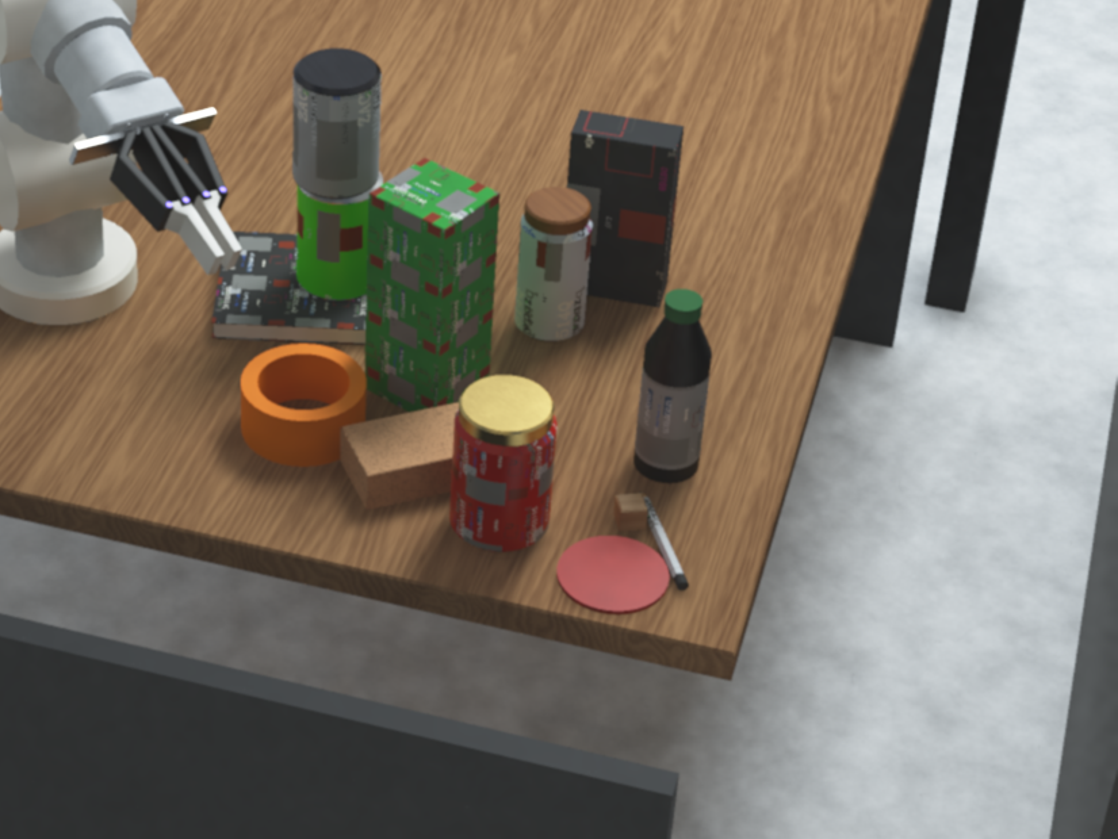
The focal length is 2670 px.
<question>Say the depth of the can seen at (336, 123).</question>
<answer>7.3 ft</answer>
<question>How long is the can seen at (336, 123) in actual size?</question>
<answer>0.4 ft</answer>
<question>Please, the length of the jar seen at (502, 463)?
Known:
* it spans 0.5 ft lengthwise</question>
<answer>0.5 ft</answer>
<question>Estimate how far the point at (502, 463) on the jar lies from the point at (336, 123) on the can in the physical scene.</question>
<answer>1.3 ft</answer>
